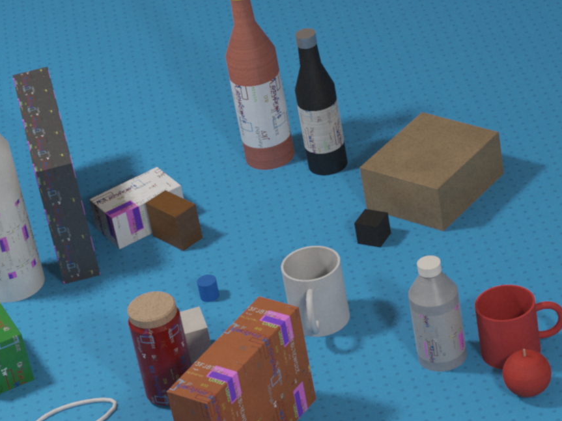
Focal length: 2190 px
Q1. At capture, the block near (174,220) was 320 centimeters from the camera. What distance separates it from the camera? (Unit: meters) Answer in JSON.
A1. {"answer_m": 3.2}

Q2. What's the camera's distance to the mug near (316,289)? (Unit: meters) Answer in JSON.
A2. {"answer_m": 2.96}

